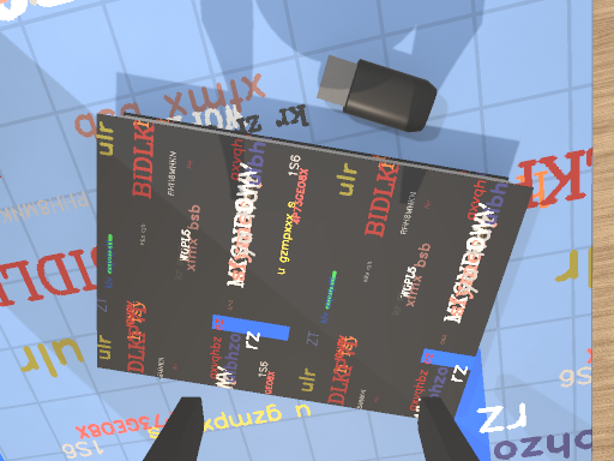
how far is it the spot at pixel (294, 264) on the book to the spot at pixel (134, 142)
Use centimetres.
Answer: about 10.2 cm
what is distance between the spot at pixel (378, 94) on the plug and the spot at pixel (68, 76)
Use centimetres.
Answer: about 16.7 cm
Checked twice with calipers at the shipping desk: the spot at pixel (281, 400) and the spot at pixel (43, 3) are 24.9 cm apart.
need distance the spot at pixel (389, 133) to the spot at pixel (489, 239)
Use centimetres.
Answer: about 7.1 cm
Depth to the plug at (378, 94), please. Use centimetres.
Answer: about 17.9 cm
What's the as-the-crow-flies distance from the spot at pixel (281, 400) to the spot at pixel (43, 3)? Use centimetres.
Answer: 24.9 cm
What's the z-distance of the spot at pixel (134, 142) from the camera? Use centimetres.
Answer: about 18.1 cm
